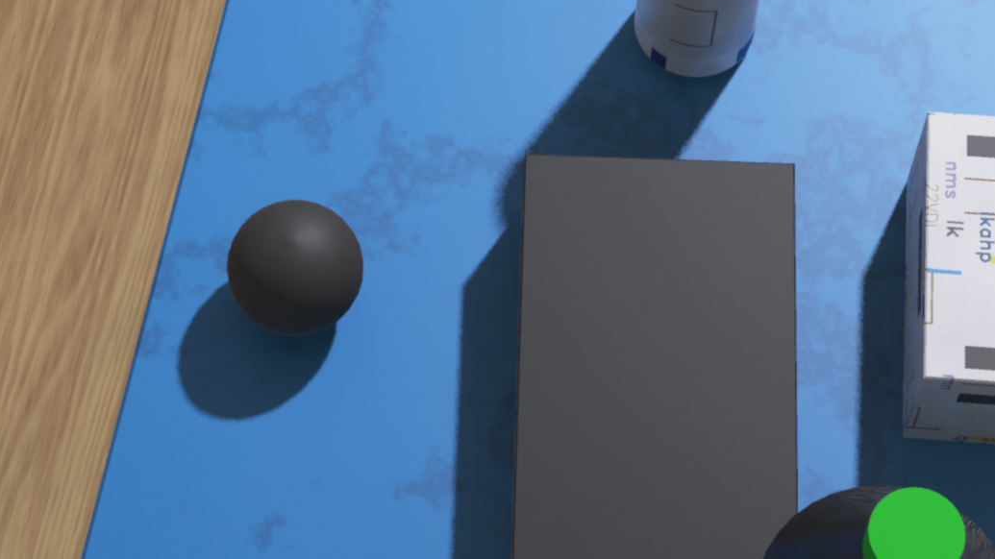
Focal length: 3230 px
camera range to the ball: 1.31 m
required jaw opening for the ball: 0.06 m
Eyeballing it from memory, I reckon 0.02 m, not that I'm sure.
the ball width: 0.06 m
